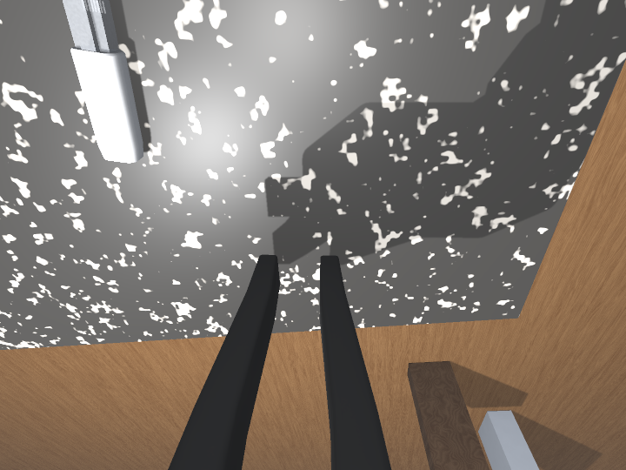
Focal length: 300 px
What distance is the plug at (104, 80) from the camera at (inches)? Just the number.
4.3
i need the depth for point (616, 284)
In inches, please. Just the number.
52.8
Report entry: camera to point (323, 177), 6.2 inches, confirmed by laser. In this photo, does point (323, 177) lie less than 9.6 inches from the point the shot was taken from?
Yes.
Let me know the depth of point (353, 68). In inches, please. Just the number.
5
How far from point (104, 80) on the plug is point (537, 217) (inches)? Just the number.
8.6
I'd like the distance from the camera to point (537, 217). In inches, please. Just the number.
6.6
